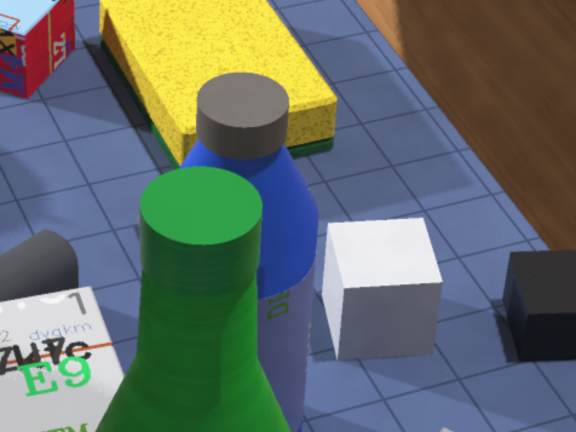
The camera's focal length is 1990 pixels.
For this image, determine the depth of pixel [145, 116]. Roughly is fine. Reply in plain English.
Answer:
The distance from the camera to pixel [145, 116] is 89 cm.
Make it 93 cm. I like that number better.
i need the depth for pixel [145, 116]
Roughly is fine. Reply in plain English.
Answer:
The camera sees pixel [145, 116] at a depth of 89 cm.
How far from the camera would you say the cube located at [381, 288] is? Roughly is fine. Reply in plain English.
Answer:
The distance between the lens and the cube located at [381, 288] is 76 cm.
